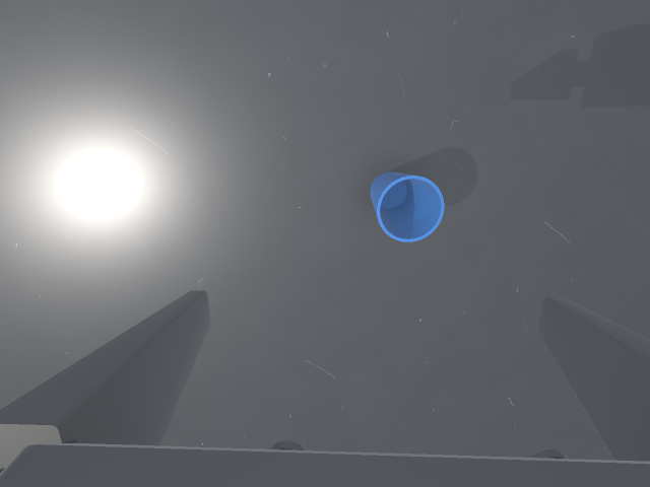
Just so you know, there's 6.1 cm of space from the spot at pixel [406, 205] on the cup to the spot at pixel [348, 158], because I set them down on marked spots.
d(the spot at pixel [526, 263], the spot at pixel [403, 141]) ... 16.2 cm
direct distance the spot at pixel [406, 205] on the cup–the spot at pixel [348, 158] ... 6.1 cm
